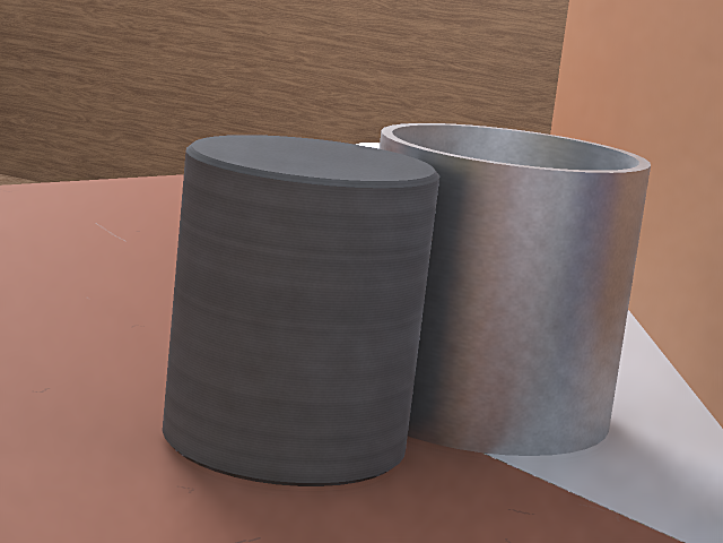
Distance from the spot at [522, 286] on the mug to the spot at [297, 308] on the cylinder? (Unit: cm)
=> That's roughly 6.8 cm.
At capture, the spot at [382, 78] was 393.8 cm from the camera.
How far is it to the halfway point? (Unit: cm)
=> That comes to 196.9 cm.
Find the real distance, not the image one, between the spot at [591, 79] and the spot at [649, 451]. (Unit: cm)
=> I get 30.9 cm.
